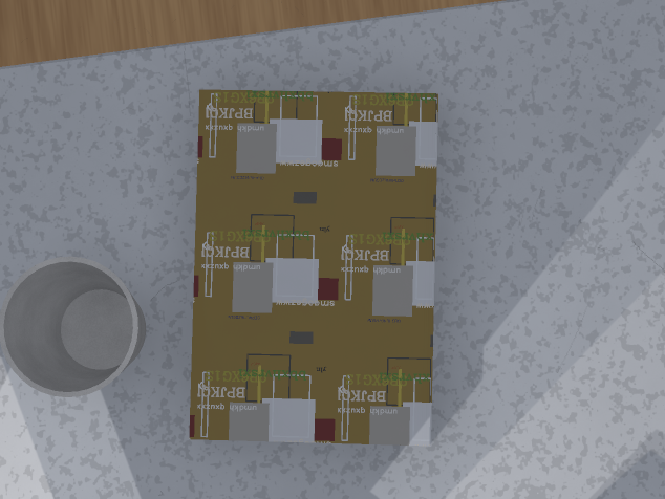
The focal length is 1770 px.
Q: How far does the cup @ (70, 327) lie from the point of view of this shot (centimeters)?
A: 111.6 centimeters
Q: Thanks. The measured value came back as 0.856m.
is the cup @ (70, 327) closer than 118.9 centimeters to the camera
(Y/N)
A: Y
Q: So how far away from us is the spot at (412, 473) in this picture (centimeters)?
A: 84.6 centimeters
